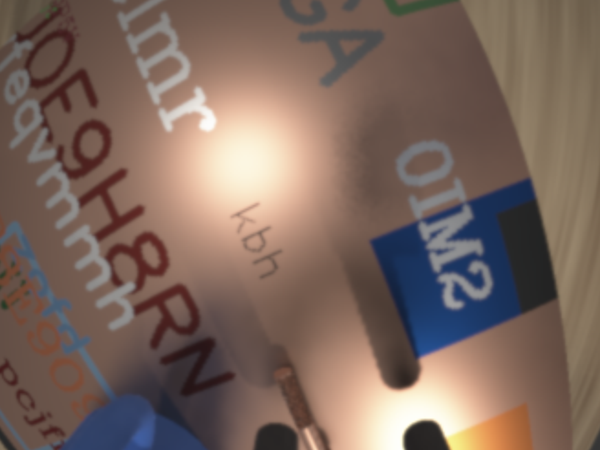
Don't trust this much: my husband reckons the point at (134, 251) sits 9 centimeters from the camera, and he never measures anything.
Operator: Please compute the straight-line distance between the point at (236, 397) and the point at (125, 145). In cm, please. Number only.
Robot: 9
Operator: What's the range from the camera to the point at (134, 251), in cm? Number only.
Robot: 11
